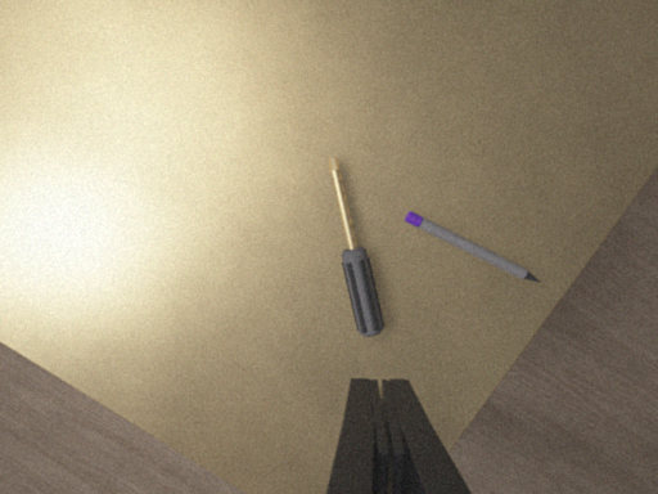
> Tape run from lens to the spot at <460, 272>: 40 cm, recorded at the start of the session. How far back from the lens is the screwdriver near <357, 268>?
37.6 cm.
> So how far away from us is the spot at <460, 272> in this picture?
It's 40 cm.
